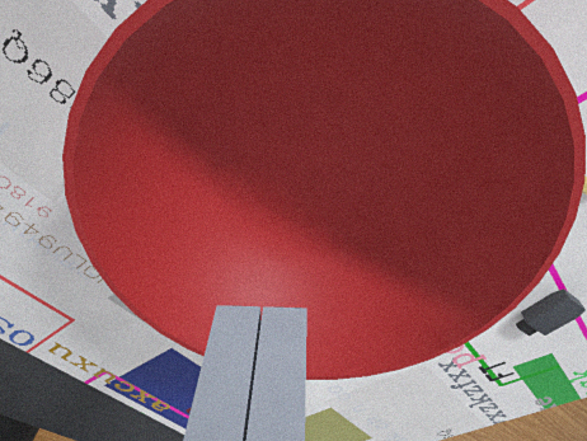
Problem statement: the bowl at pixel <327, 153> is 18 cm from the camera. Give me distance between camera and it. 18 cm
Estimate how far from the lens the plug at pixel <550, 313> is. about 22.5 cm
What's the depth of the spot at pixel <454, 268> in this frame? about 17.7 cm
